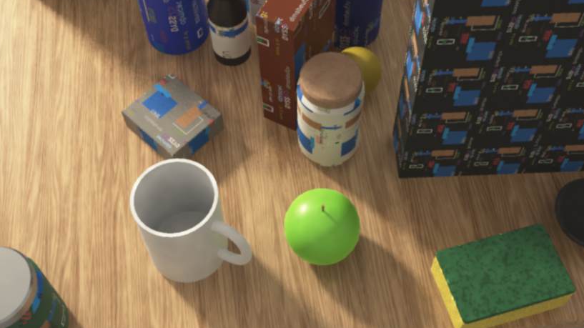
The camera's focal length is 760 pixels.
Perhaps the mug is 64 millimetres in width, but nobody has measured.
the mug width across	75 millimetres
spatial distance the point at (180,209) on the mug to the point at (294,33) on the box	221 millimetres
